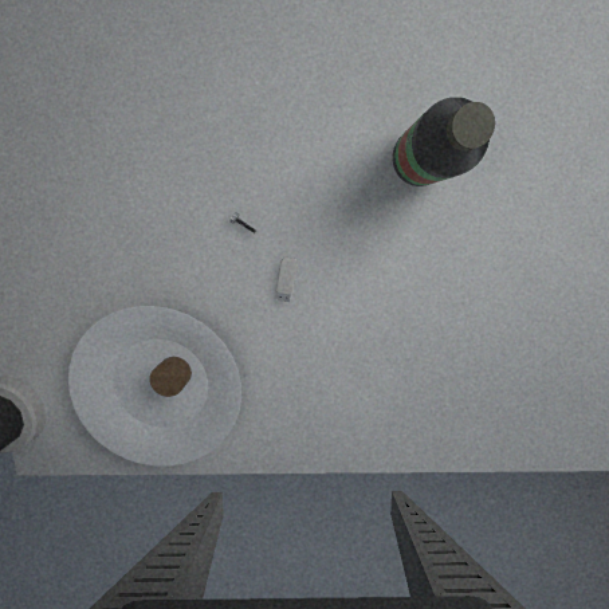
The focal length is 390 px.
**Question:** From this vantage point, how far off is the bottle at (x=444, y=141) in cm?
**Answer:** 29.4 centimeters

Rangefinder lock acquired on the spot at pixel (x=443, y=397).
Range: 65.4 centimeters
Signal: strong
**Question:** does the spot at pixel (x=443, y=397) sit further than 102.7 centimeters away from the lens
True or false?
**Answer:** false

